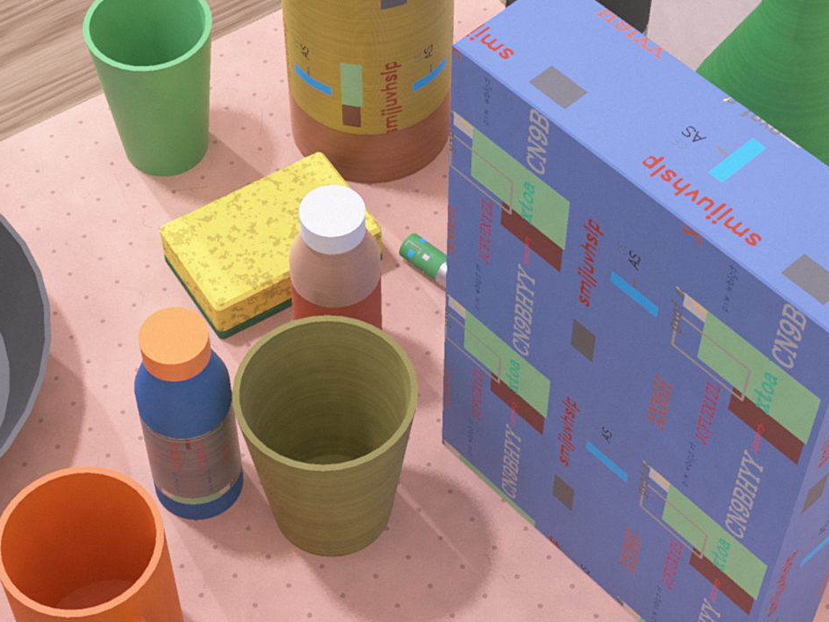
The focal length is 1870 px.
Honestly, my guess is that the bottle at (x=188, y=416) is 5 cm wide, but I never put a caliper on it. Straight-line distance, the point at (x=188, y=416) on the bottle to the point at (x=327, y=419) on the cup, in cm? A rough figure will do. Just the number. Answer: 9
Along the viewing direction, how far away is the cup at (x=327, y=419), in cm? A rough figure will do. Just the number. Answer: 88
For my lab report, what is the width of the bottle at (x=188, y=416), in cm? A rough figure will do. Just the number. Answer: 4
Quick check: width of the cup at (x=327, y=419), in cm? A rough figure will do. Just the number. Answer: 7
